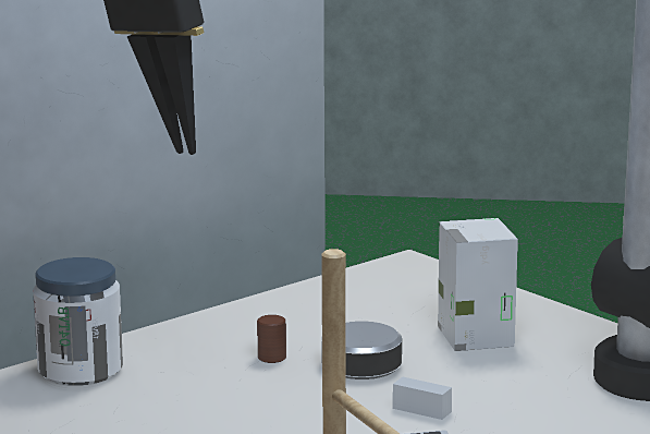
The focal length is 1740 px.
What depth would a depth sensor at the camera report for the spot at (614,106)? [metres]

4.73 m.

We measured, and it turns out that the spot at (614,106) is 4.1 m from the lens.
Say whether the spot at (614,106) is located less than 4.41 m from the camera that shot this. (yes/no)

Yes.

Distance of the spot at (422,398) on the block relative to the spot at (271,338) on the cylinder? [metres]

0.18 m.

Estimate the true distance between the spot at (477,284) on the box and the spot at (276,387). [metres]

0.21 m.

